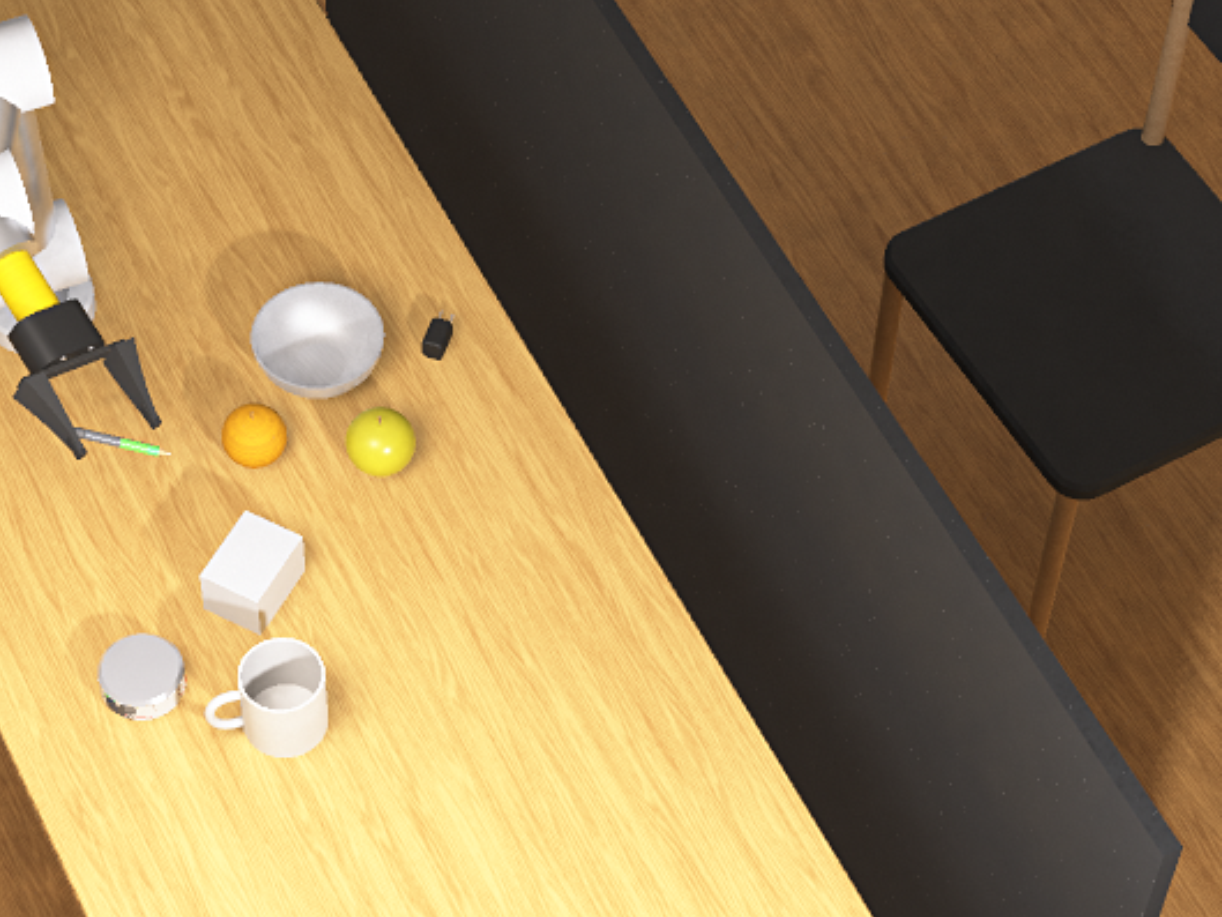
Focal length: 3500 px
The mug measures 0.1 m across.
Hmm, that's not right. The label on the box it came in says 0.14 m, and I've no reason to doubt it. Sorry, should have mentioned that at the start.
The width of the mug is 0.14 m.
